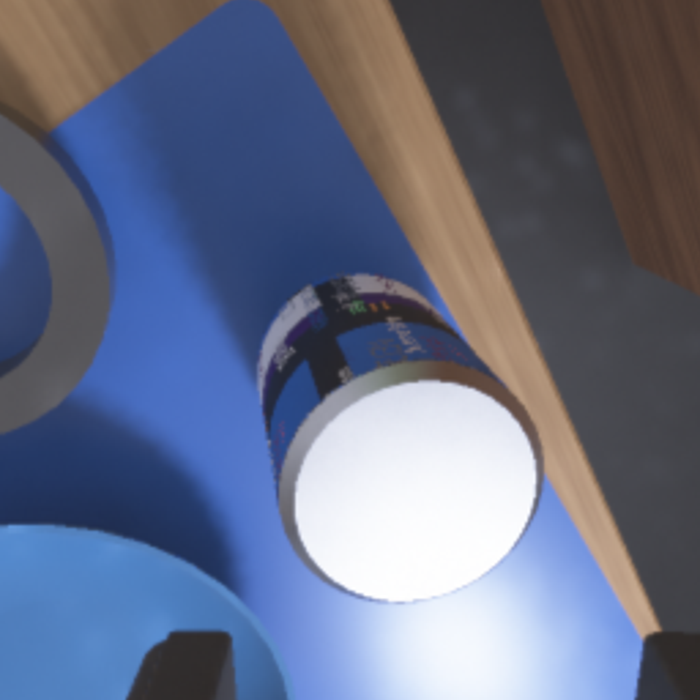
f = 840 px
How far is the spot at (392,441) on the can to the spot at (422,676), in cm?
approx 20.9 centimeters
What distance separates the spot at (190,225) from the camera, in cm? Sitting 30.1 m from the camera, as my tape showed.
About 30.1 centimeters, going by the photo. Is 30.1 m a typo?
